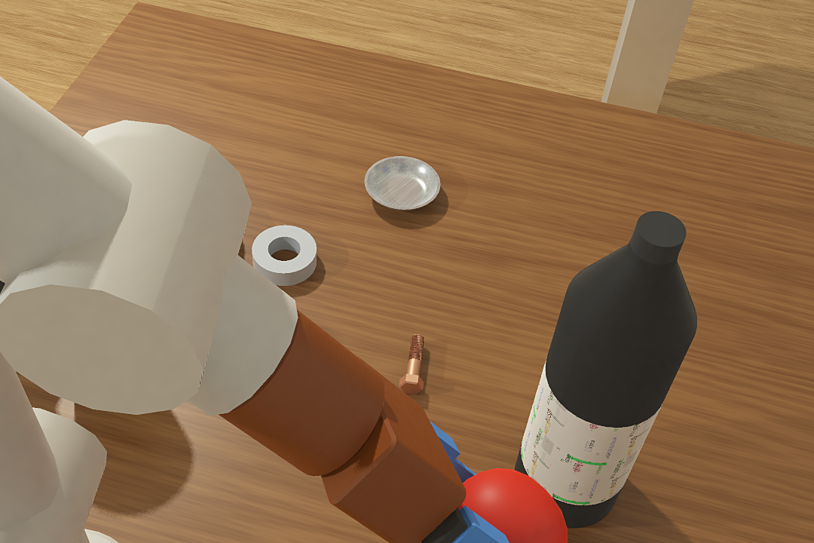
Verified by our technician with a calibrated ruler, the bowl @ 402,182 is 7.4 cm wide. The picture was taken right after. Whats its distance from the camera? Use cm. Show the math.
Real size = 7.4 cm (as stated)
Edges: (365, 183), (439, 183)
Size in the image = 439 − 365 = 74 px
Focal length ≈ 990 px
Distance from the camera = focal length × real size / size in the image = 990 × 7.4 / 74 = 99.0 cm
